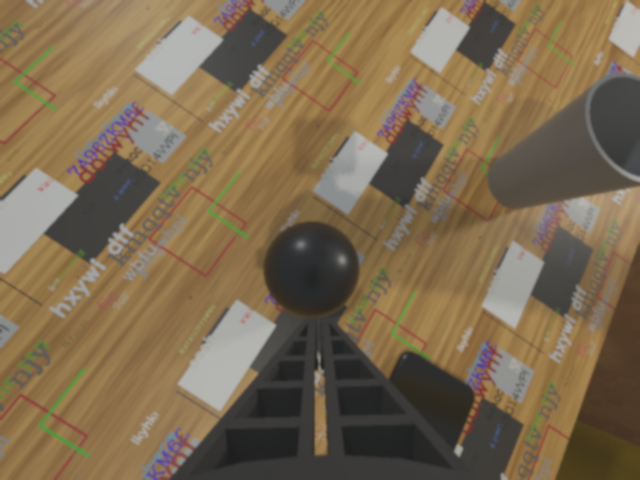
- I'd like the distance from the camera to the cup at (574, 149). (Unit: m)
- 0.192 m
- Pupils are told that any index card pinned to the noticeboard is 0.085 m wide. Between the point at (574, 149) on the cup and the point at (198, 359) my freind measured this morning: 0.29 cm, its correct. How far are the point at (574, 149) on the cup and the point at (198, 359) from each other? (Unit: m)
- Roughly 0.294 m. The 0.29 cm figure must have the wrong number or unit.
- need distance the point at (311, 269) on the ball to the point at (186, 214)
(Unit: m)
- 0.121 m
